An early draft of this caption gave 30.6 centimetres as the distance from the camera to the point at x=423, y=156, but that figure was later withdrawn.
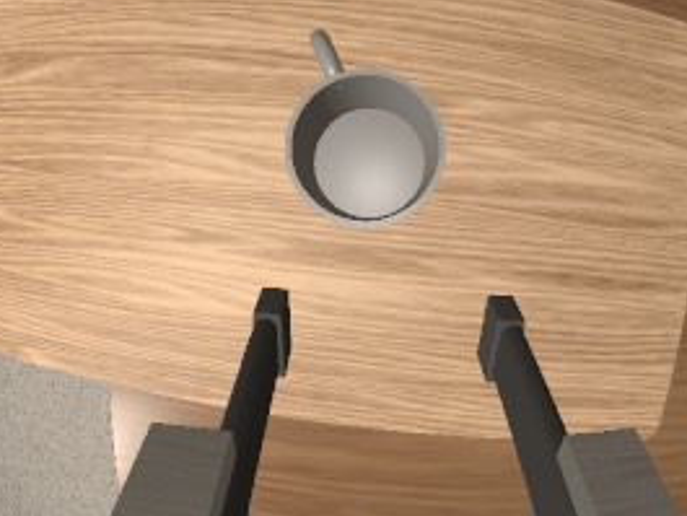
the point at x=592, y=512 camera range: 7 centimetres
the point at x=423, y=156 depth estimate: 29.3 centimetres
